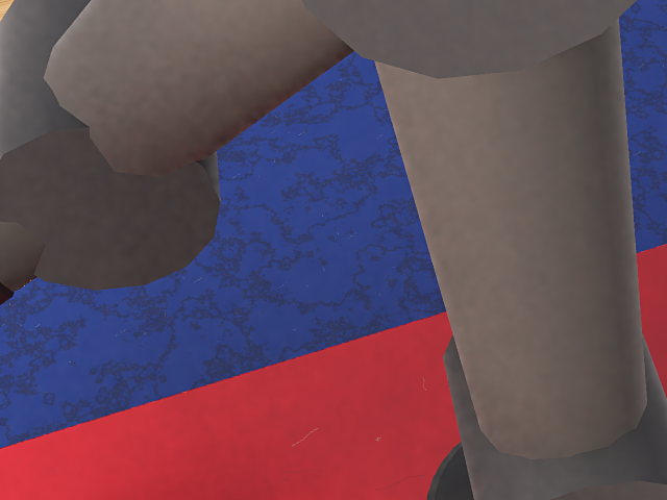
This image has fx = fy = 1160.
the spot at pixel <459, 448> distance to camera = 60.8 centimeters
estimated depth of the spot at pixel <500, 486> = 48.2 centimeters
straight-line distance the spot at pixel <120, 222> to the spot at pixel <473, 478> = 18.8 centimeters
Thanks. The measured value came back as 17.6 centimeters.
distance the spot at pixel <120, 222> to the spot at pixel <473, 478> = 17.6 centimeters
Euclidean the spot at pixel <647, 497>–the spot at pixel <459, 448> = 14.2 centimeters
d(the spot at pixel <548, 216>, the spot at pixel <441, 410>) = 30.3 centimeters
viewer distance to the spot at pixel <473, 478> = 47.5 centimeters
